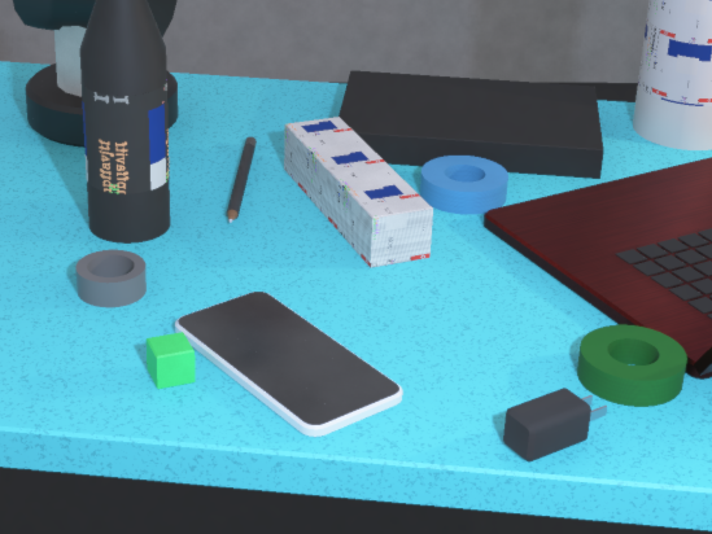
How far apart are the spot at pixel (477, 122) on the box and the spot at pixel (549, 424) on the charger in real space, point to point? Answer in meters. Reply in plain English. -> A string stretched from the spot at pixel (477, 122) on the box to the spot at pixel (549, 424) on the charger would measure 0.43 m.
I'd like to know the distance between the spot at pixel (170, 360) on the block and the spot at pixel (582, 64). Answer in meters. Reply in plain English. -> As the crow flies, the spot at pixel (170, 360) on the block to the spot at pixel (582, 64) is 3.18 m.
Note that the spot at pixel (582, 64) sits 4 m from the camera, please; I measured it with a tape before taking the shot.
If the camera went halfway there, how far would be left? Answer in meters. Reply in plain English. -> That comes to 2 m.
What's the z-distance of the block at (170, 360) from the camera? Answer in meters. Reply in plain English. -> The z-distance from the camera to the block at (170, 360) is 0.91 m.
